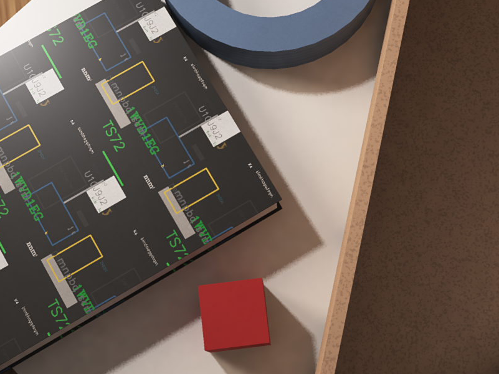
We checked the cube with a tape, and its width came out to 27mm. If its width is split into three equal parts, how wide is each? That comes to 9mm.
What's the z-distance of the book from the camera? The camera is 394mm from the book.
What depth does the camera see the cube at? Depth: 379mm.
